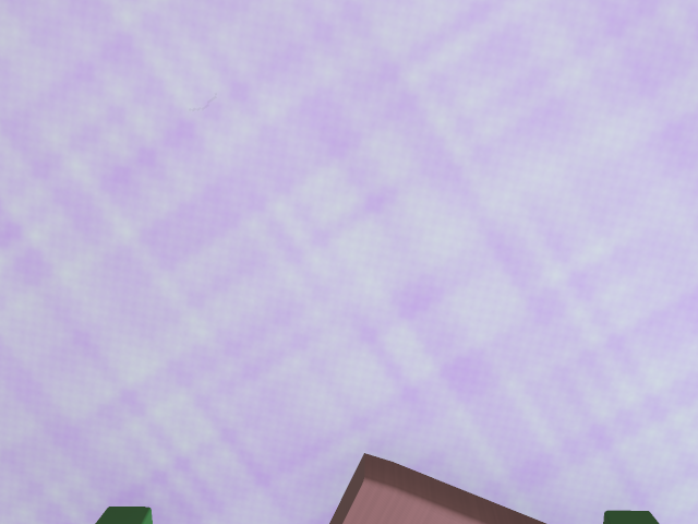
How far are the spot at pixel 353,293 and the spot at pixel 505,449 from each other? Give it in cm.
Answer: 4.5 centimeters
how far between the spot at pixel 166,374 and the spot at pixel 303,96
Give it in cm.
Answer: 6.1 centimeters
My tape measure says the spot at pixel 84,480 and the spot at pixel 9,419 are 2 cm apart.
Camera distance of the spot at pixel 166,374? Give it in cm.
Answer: 14 centimeters
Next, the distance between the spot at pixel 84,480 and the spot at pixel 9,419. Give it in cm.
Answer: 2 centimeters
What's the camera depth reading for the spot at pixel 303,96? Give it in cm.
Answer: 12.4 centimeters
